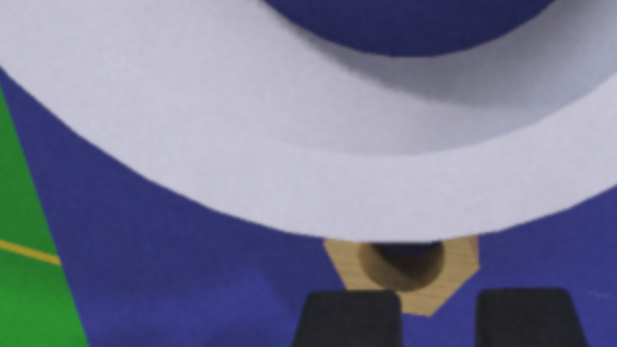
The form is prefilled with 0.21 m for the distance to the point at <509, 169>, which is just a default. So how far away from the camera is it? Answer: Its depth is about 0.07 m.
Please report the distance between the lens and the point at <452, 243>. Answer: 0.11 m or so.
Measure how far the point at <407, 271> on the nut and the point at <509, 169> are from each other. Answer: I'd say 0.06 m.
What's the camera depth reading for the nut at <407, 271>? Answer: I'd say 0.12 m.
